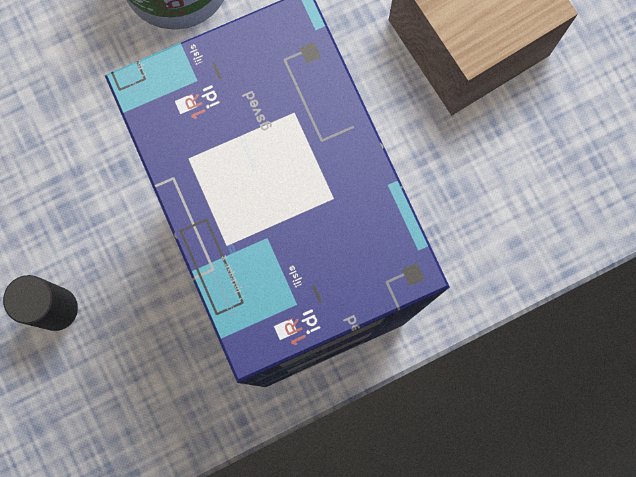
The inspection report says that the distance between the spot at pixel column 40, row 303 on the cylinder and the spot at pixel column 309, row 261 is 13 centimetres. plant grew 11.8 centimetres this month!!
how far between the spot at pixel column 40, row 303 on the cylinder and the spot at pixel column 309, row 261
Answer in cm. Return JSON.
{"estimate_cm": 13}

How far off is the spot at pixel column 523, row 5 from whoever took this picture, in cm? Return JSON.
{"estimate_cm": 34.4}

